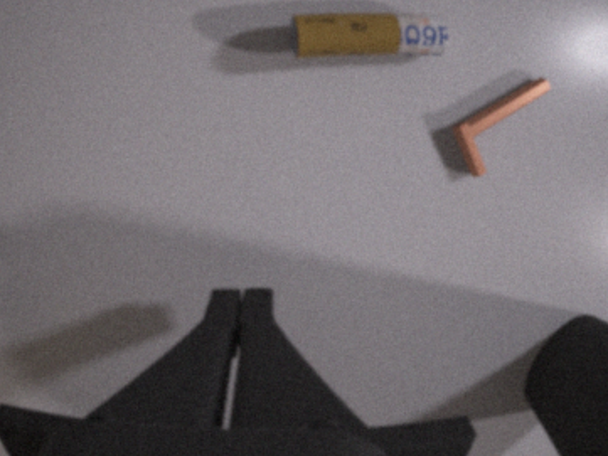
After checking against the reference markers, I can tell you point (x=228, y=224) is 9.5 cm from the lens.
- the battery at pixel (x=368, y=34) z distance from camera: 7.8 cm
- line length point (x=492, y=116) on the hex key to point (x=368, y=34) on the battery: 4.1 cm
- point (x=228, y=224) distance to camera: 9.5 cm
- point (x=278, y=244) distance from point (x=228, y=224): 1.4 cm
